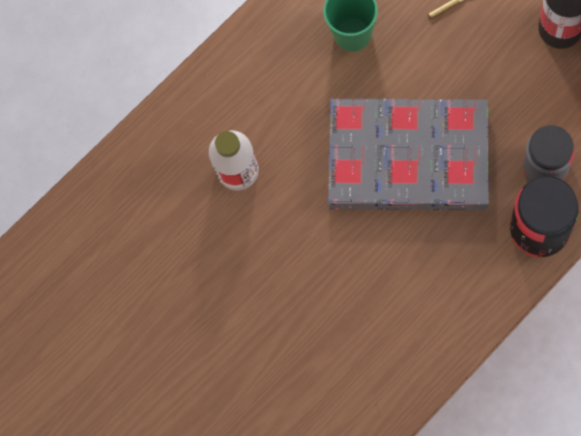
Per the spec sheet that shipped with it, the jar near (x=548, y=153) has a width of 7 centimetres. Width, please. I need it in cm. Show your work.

Real span = 7.0 cm (given)
Answer: 7.0 cm
